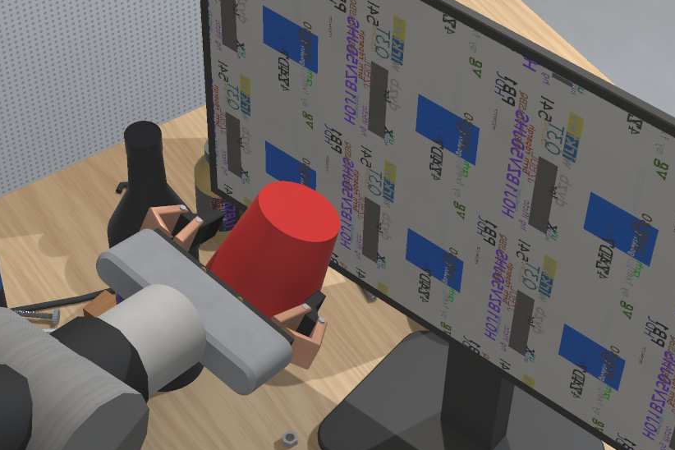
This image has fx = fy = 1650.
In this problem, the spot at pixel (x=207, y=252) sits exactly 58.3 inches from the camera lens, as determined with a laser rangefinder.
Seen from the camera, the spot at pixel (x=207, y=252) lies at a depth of 58.3 inches.
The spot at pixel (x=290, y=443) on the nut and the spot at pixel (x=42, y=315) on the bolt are 9.8 inches apart.
